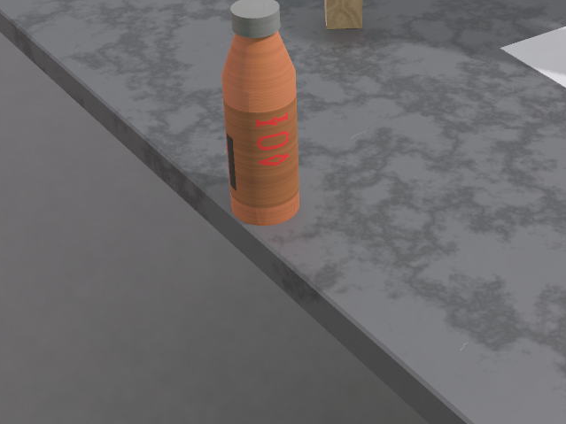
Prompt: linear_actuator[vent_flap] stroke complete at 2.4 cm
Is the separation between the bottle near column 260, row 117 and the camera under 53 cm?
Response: Nope.

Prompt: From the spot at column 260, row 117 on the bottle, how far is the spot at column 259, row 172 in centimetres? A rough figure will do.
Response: 4 cm.

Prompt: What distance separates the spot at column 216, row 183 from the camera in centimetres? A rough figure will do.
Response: 75 cm.

